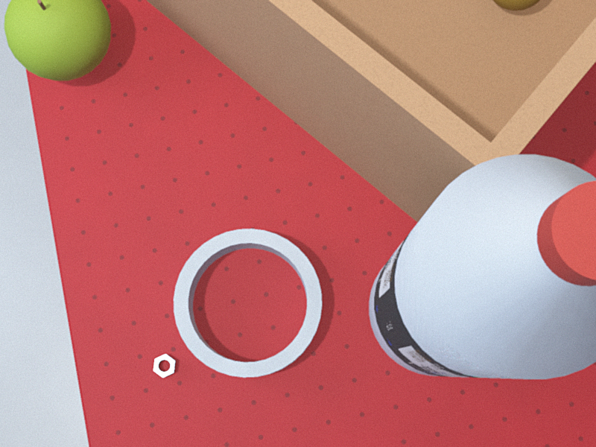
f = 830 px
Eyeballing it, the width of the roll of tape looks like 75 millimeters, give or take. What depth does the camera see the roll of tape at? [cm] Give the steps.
True size ≈ 9.4 cm
Opposite edges: (173, 302), (321, 302)
Apparent size = 321 - 173 = 148 px
Distance from the camera = focal length · true size / apparent size = 830 · 9.4 / 148 = 52.7 cm
